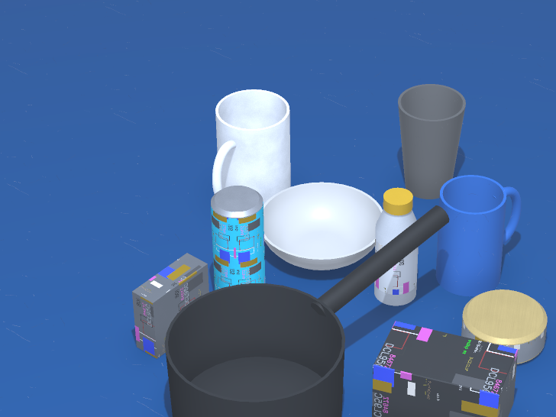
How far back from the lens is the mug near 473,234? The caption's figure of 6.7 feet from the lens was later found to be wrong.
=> It's about 6 feet away.
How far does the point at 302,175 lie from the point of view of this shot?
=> I'd estimate 6.8 feet.
